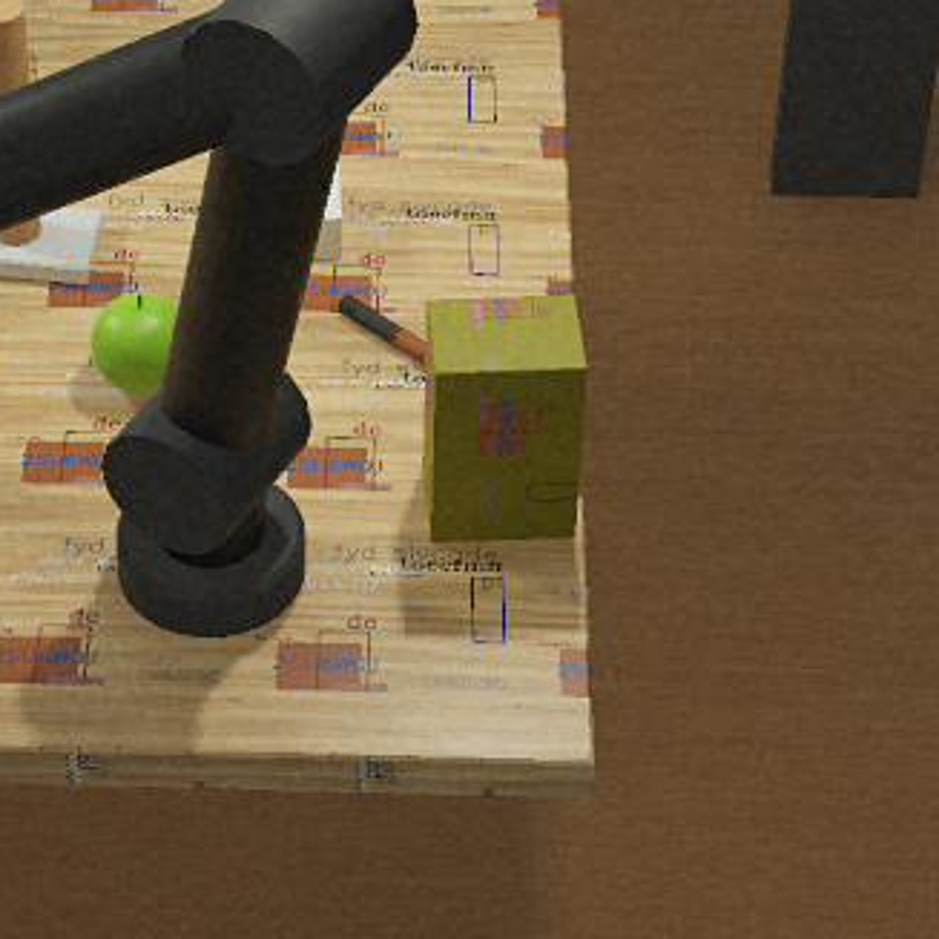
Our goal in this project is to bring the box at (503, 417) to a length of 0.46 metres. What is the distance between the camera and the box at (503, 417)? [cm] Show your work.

True size ≈ 14.0 cm
Edge pixels: (505, 297), (505, 538)
Size in pixels = 538 - 297 = 241 px
Focal length ≈ 3170 px
Distance from the camera = focal length * true size / size in pixels = 3170 * 14.0 / 241 = 184.1 cm
